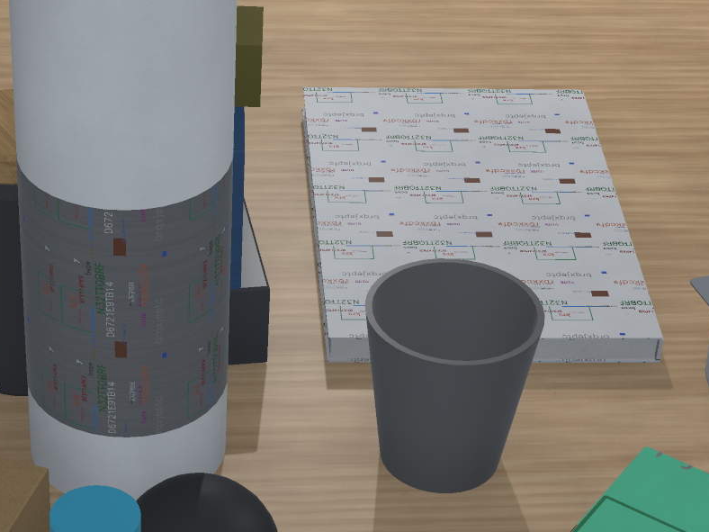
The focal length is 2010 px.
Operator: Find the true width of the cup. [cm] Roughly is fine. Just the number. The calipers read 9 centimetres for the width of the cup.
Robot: 9
